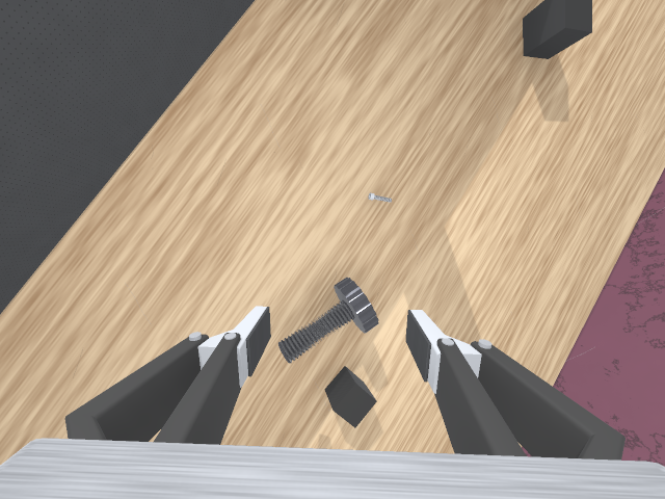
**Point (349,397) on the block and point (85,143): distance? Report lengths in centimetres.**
About 78 cm.

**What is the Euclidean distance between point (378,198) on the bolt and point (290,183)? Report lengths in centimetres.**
Estimated: 8 cm.

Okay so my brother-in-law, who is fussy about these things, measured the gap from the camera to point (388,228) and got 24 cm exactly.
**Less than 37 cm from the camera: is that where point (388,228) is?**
Yes.

